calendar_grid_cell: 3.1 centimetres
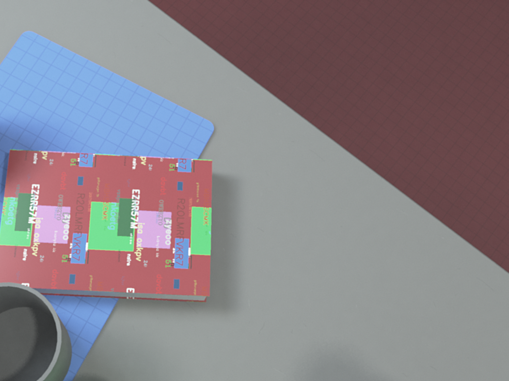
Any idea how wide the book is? 12.9 centimetres.
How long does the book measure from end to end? 18.4 centimetres.
